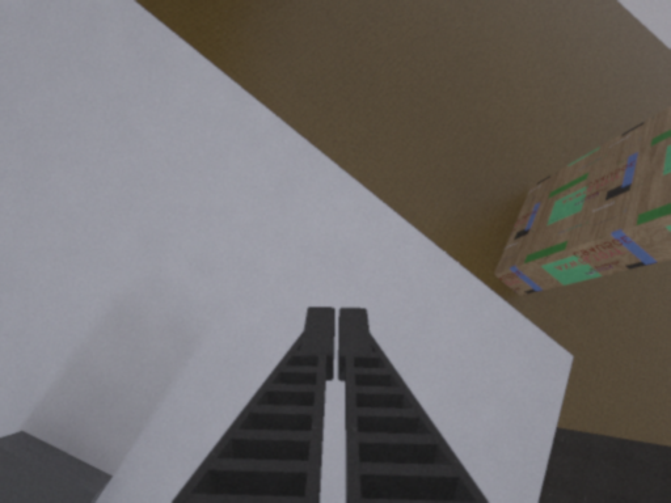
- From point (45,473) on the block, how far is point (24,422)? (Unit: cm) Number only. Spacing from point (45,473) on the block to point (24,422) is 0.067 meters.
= 6.7
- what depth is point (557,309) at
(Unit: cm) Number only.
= 196.3
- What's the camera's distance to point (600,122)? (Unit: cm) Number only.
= 280.5
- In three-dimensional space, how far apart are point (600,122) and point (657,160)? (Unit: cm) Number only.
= 181.8
